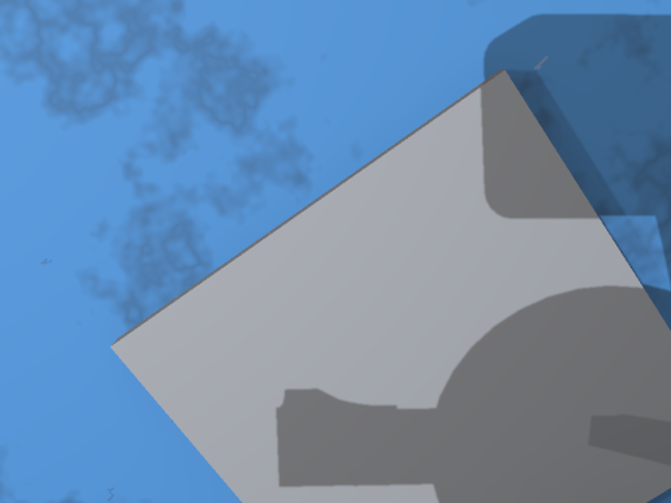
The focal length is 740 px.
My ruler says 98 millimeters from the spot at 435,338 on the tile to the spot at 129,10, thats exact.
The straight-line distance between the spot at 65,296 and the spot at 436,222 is 88 millimeters.
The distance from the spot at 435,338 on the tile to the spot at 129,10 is 98 millimeters.
